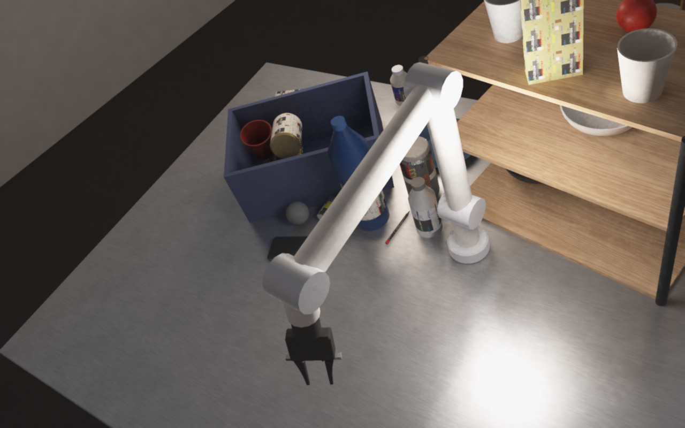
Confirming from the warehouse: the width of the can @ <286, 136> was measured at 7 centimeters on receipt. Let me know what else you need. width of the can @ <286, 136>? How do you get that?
True size = 7.0 cm (given)
No estimate is needed, so the answer is 7.0 cm.
